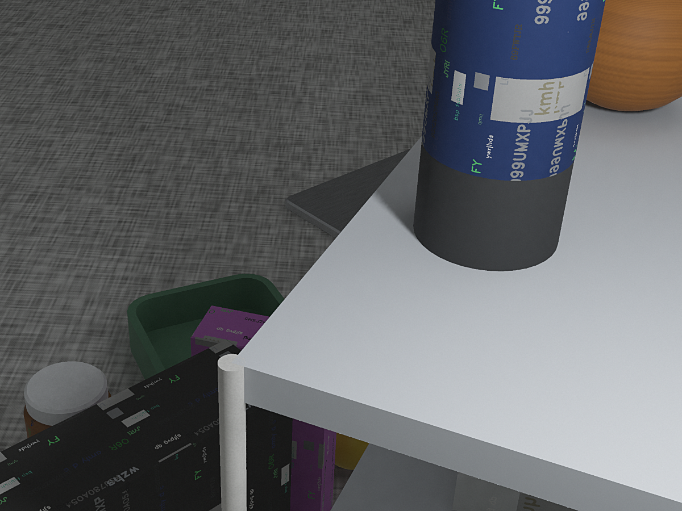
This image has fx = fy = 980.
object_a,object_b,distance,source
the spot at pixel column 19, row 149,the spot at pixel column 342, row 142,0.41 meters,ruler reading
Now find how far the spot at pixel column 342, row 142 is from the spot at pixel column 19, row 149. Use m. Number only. 0.41
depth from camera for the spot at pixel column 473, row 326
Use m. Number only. 0.35
